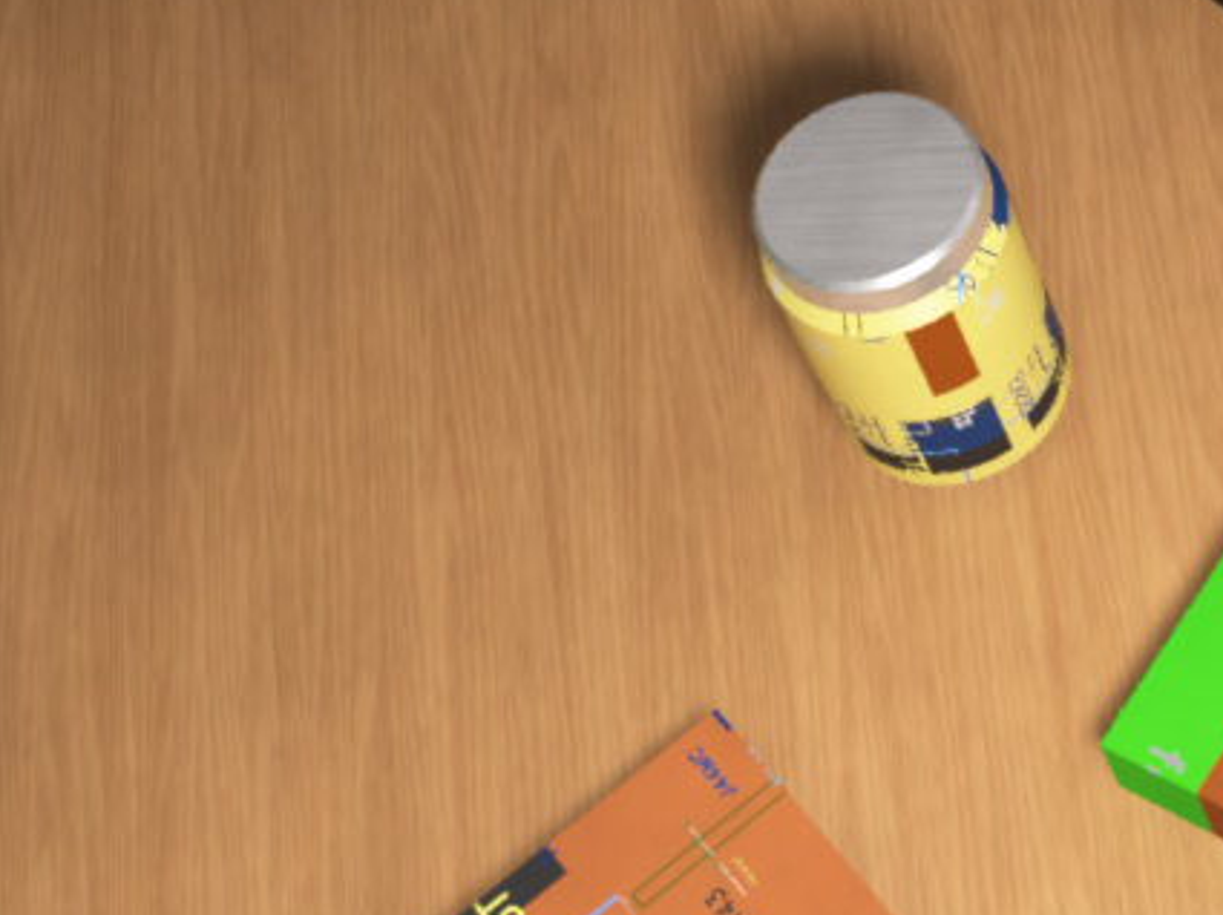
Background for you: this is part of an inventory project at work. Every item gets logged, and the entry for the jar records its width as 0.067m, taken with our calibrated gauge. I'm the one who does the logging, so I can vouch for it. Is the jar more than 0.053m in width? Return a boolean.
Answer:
true
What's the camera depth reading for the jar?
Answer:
0.904m
